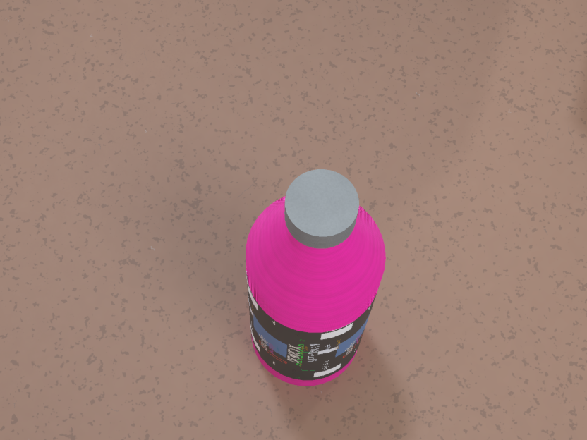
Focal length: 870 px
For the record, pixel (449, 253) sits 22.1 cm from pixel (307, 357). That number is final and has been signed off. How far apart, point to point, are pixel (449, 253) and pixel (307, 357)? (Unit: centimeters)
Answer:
22.1 cm
